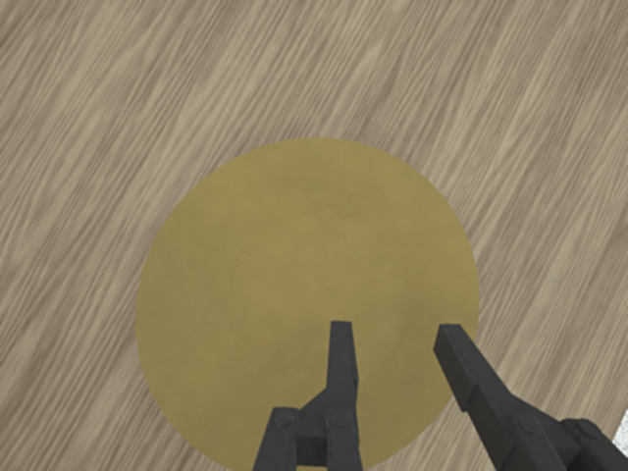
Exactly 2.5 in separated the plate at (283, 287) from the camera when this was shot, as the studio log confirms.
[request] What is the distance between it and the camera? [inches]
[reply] 2.5 in.
